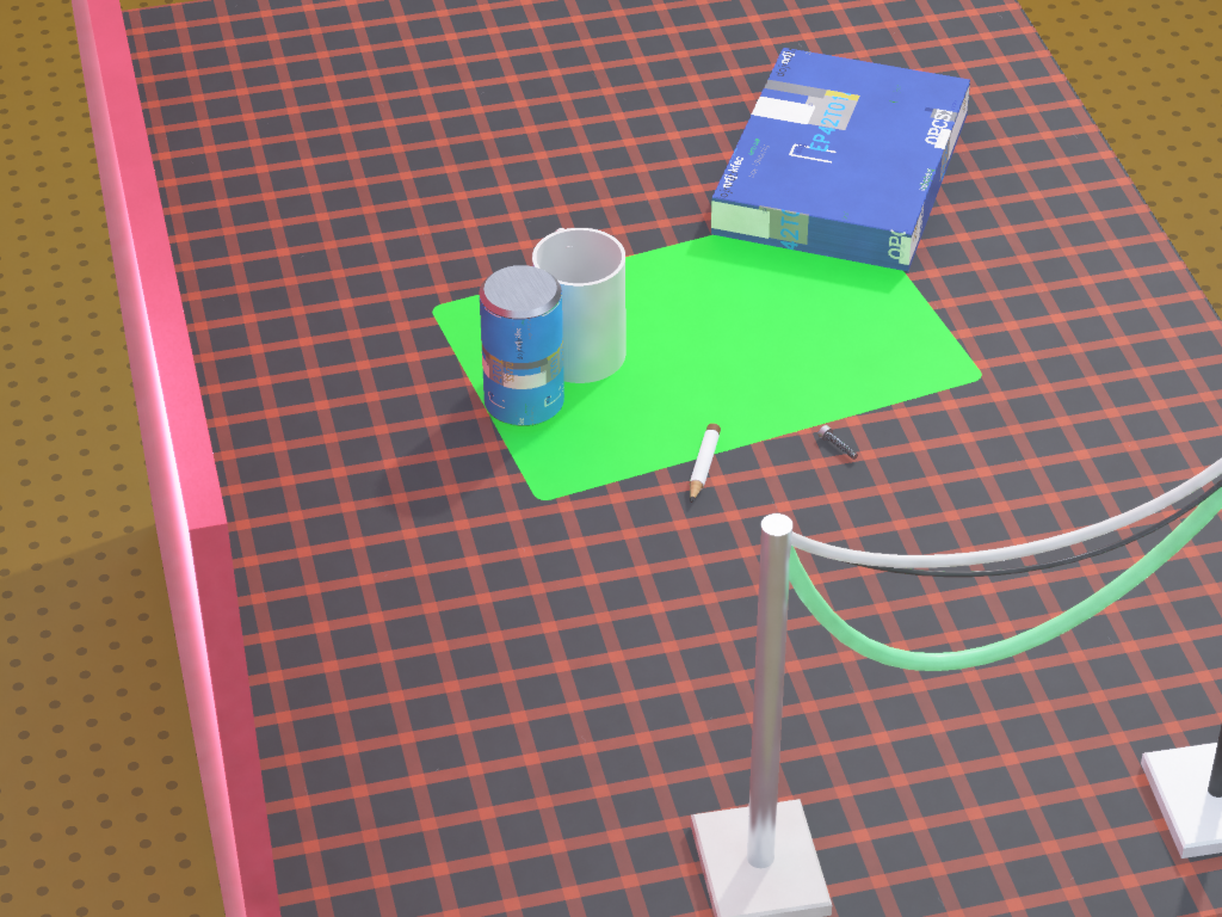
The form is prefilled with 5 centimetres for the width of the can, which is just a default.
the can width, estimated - 7 centimetres
